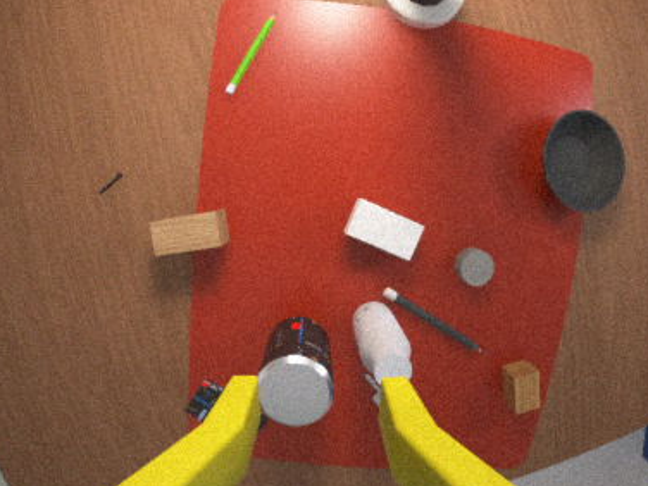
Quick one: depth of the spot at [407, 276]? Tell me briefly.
Somewhere near 18.6 in.
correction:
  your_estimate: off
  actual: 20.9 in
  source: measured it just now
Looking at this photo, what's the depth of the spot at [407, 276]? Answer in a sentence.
The stated value is 20.9 in.
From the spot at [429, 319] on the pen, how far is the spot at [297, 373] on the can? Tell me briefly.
7.8 in
